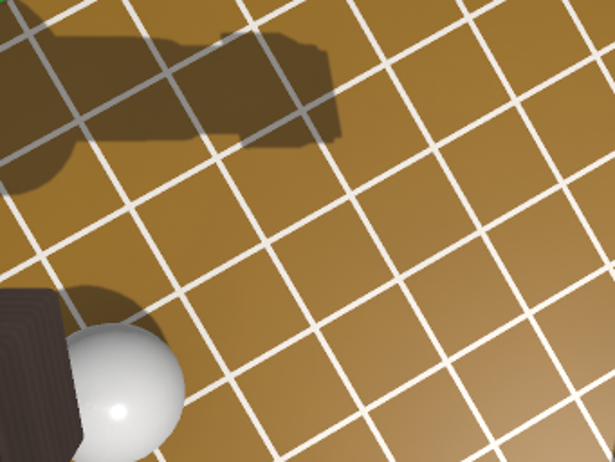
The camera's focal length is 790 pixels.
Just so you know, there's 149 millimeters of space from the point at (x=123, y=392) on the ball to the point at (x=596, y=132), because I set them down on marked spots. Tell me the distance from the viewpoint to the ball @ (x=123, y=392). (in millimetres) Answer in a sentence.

That's 195 millimeters.

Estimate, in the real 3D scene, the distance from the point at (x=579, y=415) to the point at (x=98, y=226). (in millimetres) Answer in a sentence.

I get 149 millimeters.

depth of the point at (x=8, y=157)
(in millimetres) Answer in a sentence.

It's 235 millimeters away.

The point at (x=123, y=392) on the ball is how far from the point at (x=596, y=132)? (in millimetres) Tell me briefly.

Straight line: 149 millimeters.

